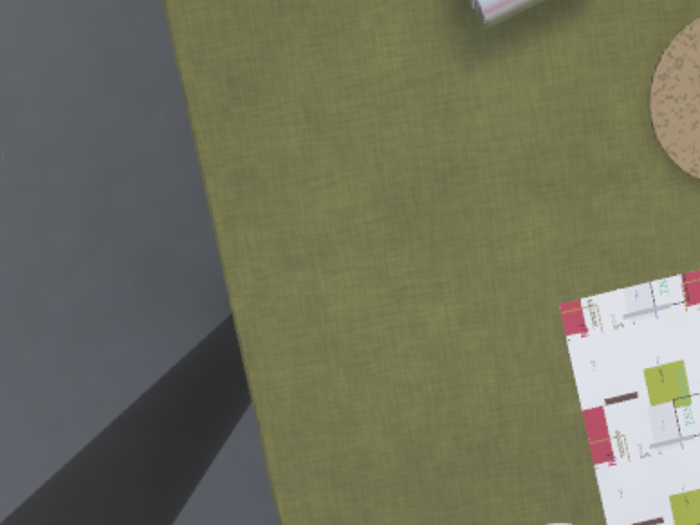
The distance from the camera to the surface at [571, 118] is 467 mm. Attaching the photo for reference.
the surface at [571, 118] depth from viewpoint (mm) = 467
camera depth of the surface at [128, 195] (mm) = 1334
